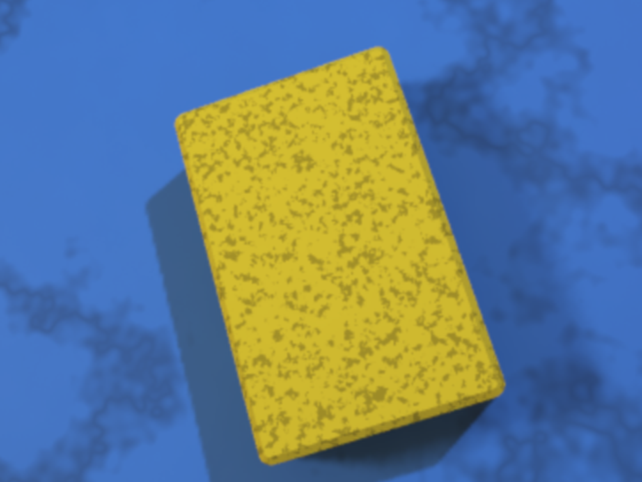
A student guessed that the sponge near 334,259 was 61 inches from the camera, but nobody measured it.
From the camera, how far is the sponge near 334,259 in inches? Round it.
9 inches
